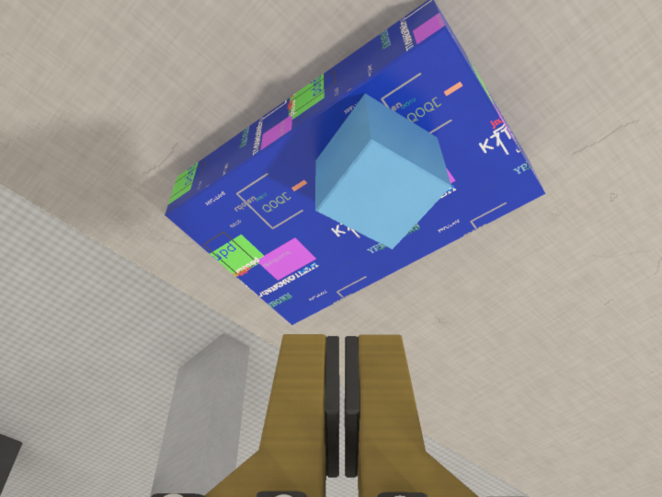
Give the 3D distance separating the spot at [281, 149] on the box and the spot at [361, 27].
About 4.8cm apart.
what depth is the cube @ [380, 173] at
Its depth is about 16.4cm.
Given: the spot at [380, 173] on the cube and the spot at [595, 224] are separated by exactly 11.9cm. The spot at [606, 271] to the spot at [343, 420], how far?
I get 164.5cm.
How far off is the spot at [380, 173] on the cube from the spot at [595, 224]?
The stated value is 11.9cm.
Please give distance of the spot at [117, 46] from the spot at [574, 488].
I get 35.5cm.
